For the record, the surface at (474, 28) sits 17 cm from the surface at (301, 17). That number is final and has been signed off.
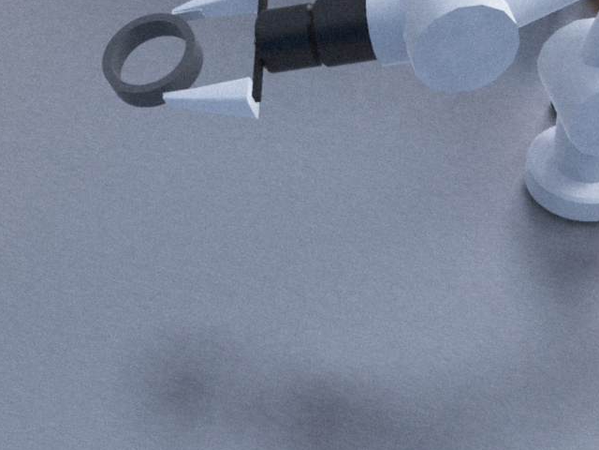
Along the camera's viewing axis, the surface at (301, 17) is 153 cm out.
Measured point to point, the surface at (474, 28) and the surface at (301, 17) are 17 cm apart.
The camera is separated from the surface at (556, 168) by 180 cm.
